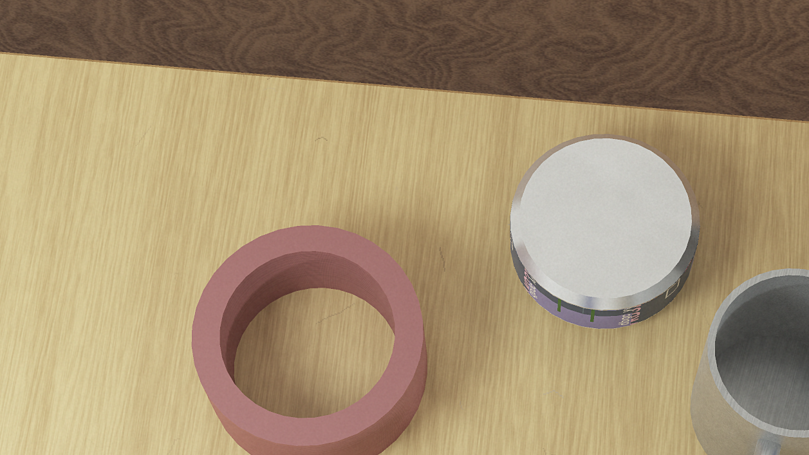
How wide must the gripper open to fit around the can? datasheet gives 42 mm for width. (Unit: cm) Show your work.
True size = 4.2 cm (as stated)
There's nothing to calculate: the width is 4.2 cm.
